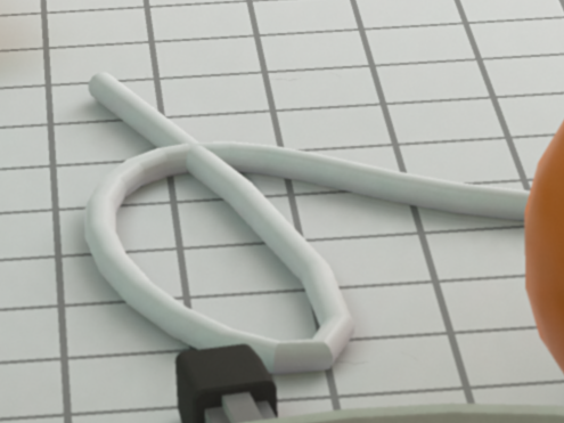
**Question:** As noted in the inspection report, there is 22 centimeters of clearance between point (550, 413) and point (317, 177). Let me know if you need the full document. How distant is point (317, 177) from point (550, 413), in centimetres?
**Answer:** 22 centimeters

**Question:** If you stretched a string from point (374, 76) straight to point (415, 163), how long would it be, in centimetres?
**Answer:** approximately 4.7 centimeters

